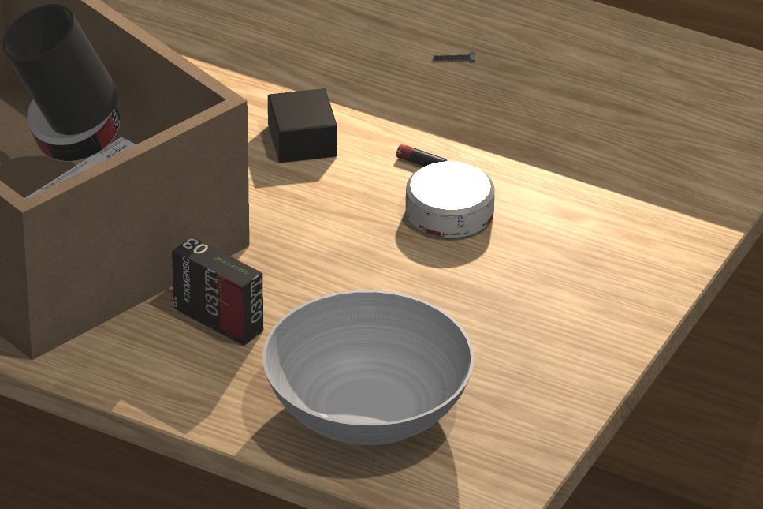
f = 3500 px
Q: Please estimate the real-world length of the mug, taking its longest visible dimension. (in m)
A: ~0.12 m.
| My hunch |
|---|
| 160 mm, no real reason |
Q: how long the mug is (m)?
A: ~0.12 m.
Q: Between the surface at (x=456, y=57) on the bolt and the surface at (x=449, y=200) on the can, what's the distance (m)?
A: ~0.28 m.
